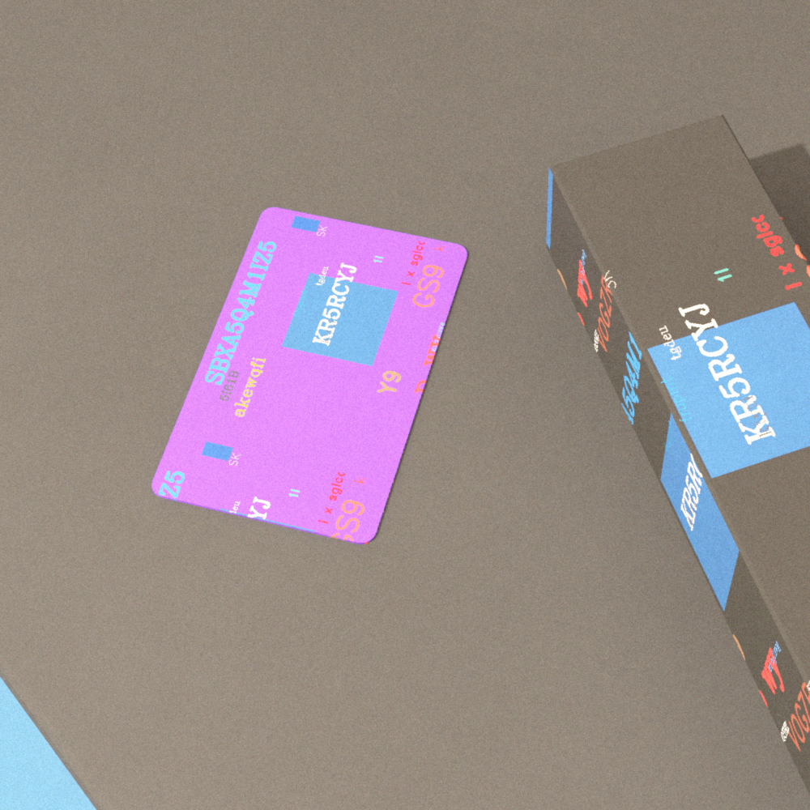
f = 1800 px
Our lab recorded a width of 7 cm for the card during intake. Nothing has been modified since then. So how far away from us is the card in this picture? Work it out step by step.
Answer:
True size = 7.0 cm (your figure)
Endpoints: (210, 338), (417, 406)
Size in pixels = √((417 - 210)² + (406 - 338)²) = 218 px
Distance = focal length · true size / size in pixels = 1800 · 7.0 / 218 = 57.8 cm
